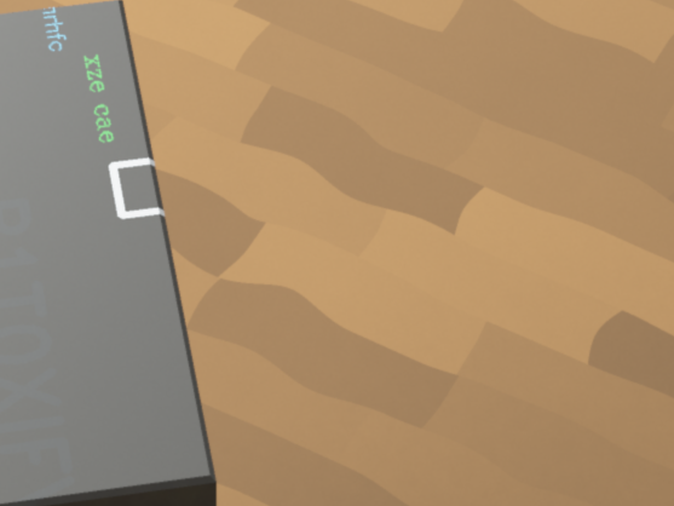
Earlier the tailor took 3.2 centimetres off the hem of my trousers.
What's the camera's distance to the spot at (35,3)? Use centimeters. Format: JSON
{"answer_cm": 74.9}
